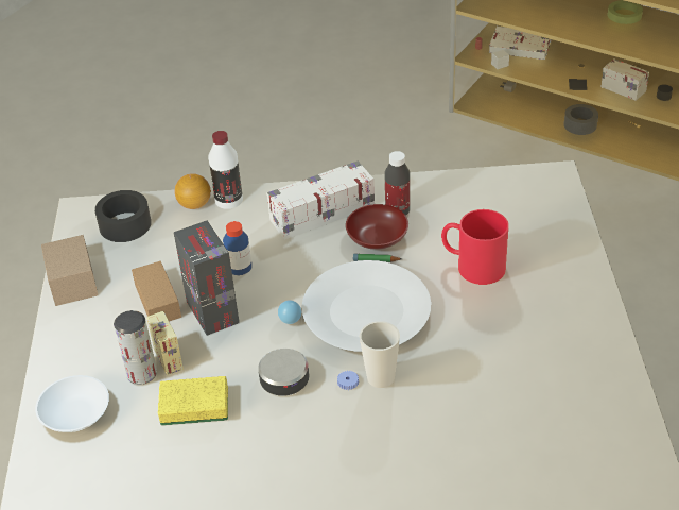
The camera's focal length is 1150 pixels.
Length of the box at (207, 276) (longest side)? 0.2 m
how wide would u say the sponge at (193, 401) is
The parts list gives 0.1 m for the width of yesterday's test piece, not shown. 0.08 m
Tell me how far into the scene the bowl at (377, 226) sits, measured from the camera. 2.25 m
